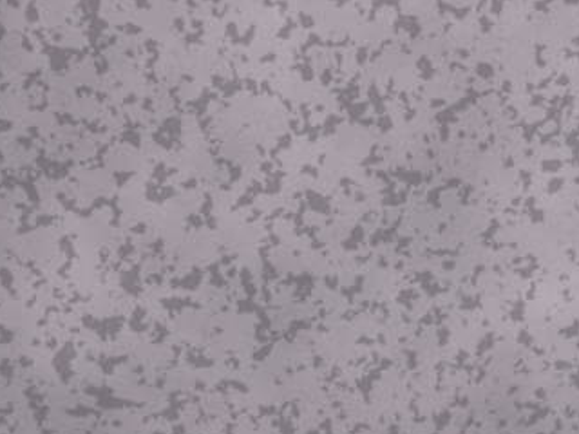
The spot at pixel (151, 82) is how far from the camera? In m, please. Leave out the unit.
0.177
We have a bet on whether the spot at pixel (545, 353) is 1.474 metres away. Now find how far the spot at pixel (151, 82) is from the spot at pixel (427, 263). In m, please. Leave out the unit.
0.083
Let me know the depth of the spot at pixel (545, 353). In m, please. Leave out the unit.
0.203
